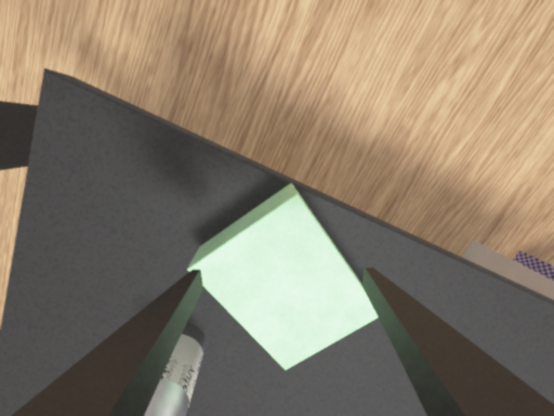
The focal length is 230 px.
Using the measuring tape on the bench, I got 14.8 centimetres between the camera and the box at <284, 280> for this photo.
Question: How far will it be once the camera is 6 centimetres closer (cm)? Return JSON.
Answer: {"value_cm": 8.8}

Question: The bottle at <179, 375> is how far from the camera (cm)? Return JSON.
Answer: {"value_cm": 15.4}

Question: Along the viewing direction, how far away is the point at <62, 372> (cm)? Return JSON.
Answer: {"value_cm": 20.1}

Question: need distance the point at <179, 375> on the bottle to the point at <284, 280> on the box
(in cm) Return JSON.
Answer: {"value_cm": 9.4}

